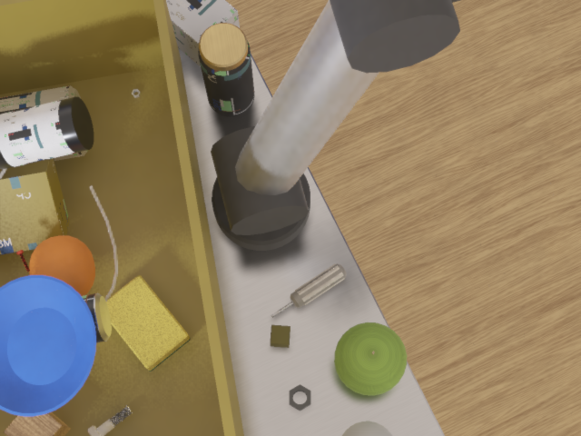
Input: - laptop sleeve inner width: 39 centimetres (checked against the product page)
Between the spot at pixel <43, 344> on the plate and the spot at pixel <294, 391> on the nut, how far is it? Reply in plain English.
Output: They're about 29.7 centimetres apart.
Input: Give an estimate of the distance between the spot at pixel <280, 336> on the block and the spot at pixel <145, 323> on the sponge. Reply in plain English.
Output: 15.8 centimetres
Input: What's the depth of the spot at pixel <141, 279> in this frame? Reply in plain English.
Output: Roughly 121.4 centimetres.
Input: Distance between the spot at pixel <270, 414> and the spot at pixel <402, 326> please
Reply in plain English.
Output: I'd say 80.3 centimetres.
